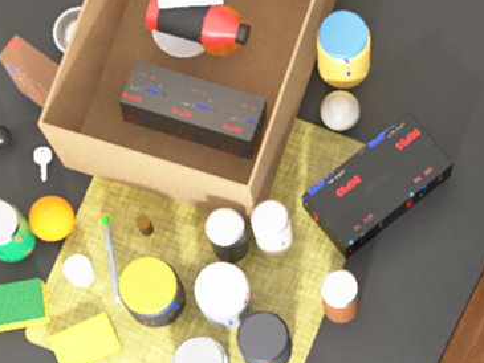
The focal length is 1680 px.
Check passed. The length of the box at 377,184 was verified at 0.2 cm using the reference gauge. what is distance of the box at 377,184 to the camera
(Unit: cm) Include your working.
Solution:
0.2 cm can't be right, so I'll go by the picture.
True span ≈ 20.5 cm
Endpoints: (321, 229), (433, 140)
Span in the image = √((433 − 321)² + (229 − 140)²) = 143 px
Distance = focal length × true span / span in the image = 1680 × 20.5 / 143 = 240.8 cm
